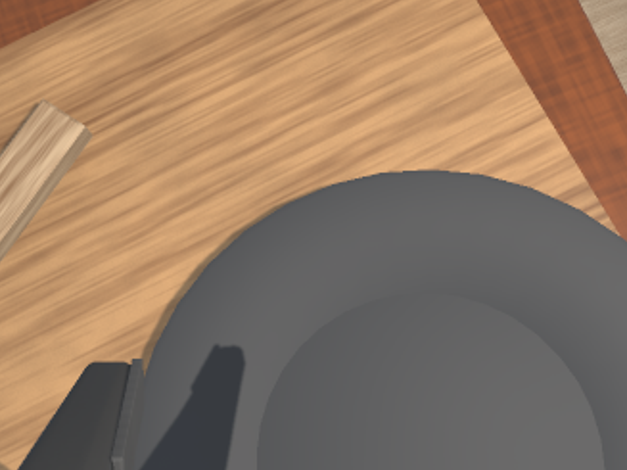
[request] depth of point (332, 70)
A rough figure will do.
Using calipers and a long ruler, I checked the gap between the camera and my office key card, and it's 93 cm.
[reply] Seen from the camera, point (332, 70) lies at a depth of 42 cm.
